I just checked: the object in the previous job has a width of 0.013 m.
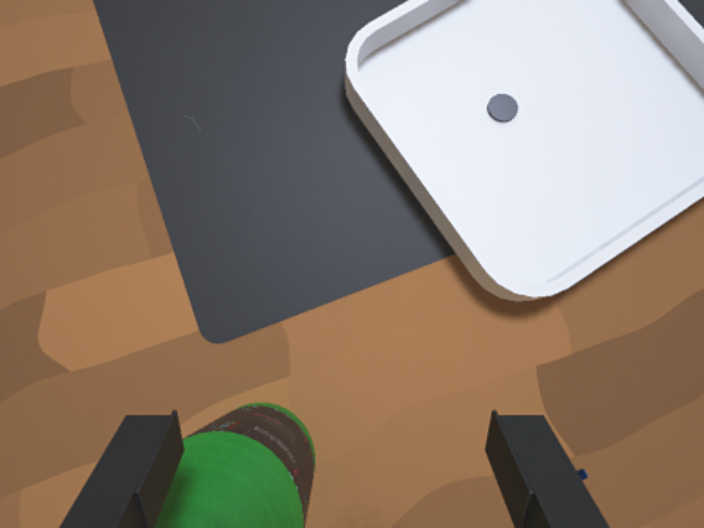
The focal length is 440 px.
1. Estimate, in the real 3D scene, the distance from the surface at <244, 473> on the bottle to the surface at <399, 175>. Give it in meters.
Roughly 0.186 m in a straight line.
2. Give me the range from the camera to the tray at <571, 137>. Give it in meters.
Approximately 0.268 m.
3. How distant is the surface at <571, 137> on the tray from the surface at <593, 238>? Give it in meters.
Looks like 0.062 m.
